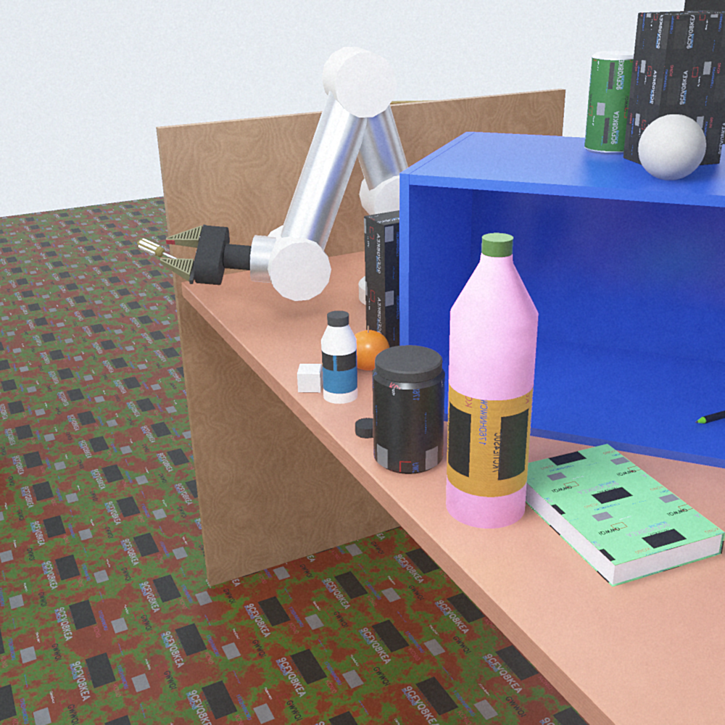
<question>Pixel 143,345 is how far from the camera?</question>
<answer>roughly 129.7 inches</answer>
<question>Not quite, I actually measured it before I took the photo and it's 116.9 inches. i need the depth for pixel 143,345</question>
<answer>116.9 inches</answer>
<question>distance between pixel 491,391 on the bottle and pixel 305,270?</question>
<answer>roughly 21.6 inches</answer>
